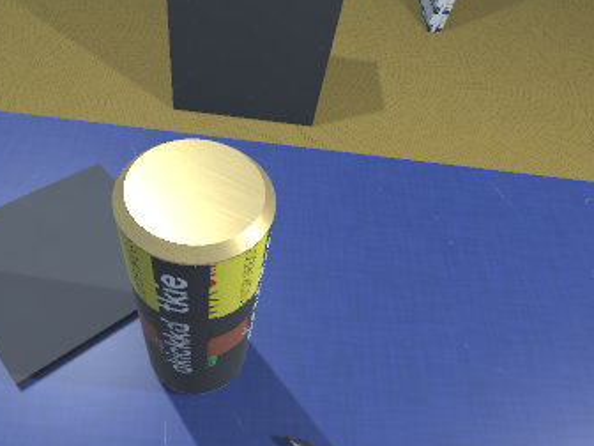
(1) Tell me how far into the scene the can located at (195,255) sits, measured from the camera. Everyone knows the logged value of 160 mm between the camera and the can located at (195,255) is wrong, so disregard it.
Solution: The can located at (195,255) sits about 140 mm away.
